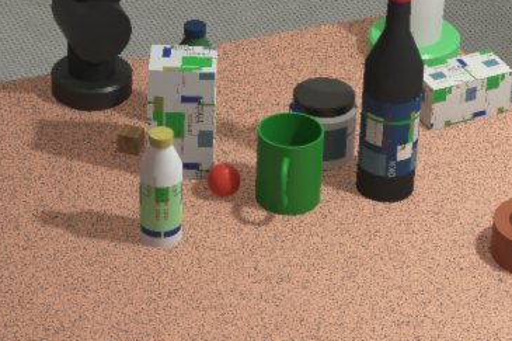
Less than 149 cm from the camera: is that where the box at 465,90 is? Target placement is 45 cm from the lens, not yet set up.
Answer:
No.
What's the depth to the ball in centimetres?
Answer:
266 cm from the camera.
